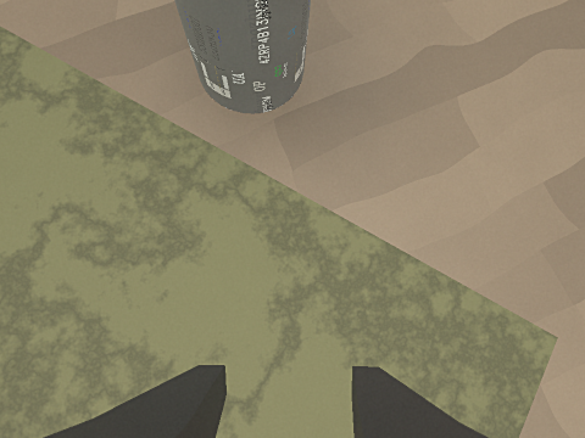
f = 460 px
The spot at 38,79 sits 0.287 metres from the camera.
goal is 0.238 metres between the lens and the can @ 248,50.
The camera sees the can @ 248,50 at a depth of 0.218 metres.
